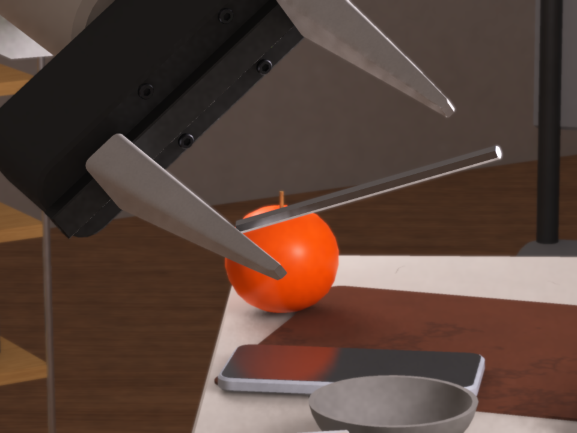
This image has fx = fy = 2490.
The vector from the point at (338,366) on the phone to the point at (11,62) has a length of 3.69 m.
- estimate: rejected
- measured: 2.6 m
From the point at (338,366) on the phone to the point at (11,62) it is 2.6 m.
